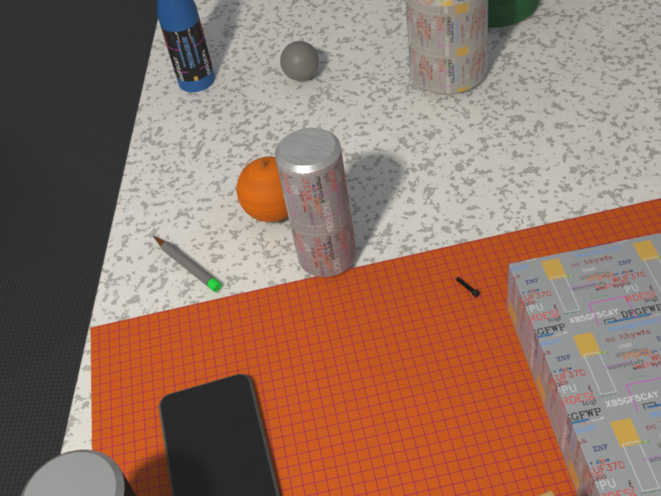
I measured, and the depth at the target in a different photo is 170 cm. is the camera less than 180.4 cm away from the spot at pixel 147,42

no

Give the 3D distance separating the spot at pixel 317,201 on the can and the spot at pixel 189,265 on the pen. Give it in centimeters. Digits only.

16

